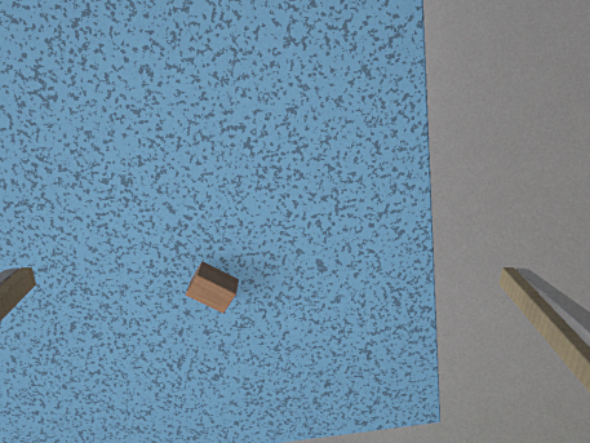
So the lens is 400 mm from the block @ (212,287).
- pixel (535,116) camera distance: 1124 mm.
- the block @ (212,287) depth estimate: 400 mm.
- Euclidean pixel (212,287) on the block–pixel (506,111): 990 mm.
